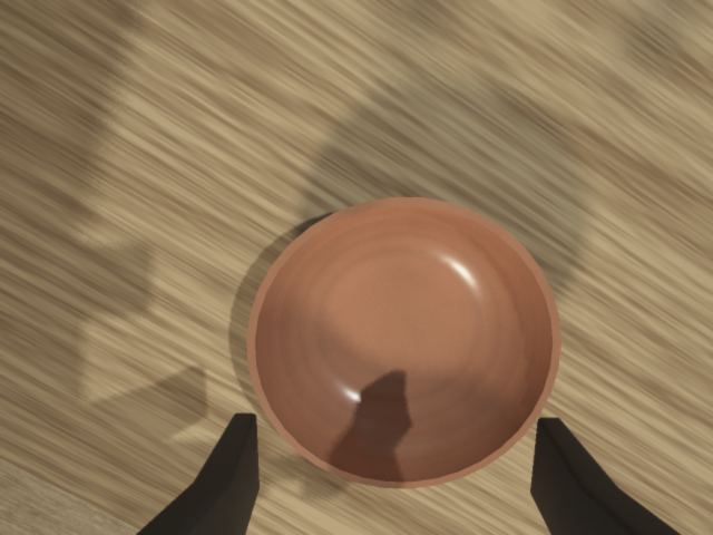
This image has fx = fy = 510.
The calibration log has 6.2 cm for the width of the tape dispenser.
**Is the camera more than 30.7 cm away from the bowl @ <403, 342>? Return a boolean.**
false

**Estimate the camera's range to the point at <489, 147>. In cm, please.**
around 19.3 cm

